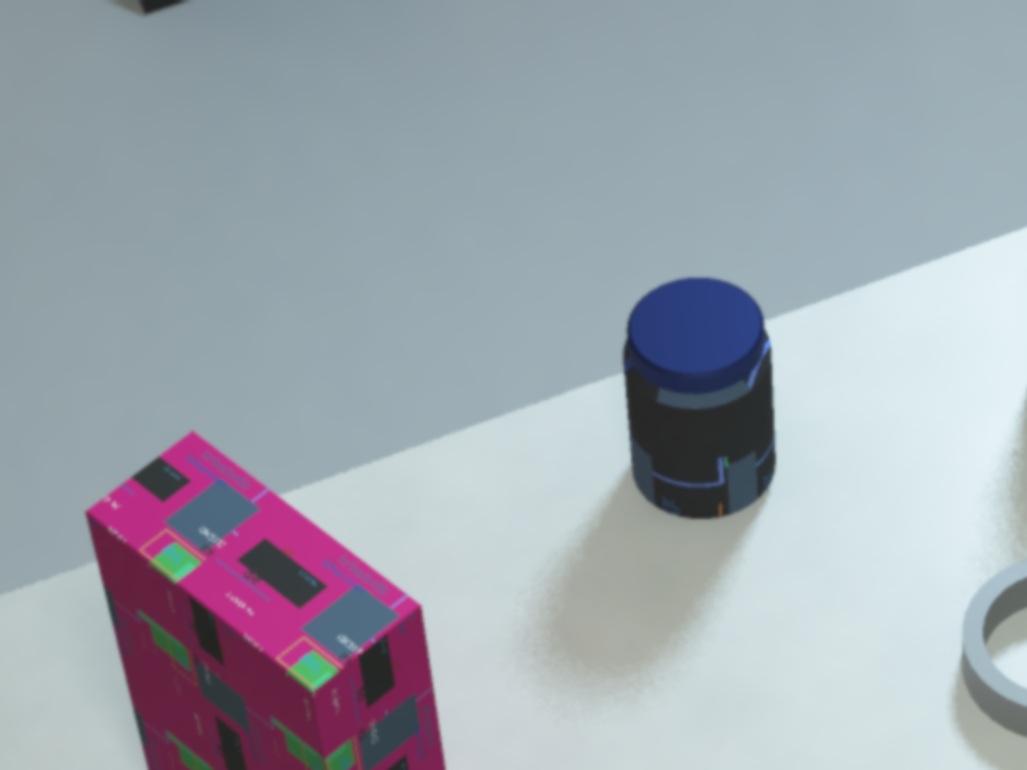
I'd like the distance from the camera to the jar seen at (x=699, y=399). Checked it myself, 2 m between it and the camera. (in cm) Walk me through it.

Depth: about 200.0 cm (given)
There's nothing to calculate: the depth is 200.0 cm.
